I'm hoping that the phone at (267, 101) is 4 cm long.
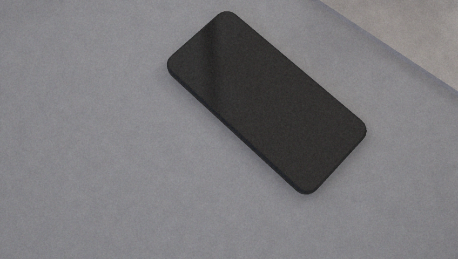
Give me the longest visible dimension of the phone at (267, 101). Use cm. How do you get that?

Distance from the camera ≈ 34.9 cm
Edge pixels: (196, 34), (339, 164)
Apparent size = √((339 - 196)² + (164 - 34)²) = 193 px
Focal length ≈ 450 px
True size = distance from the camera · apparent size / focal length = 34.9 · 193 / 450 = 15.0 cm
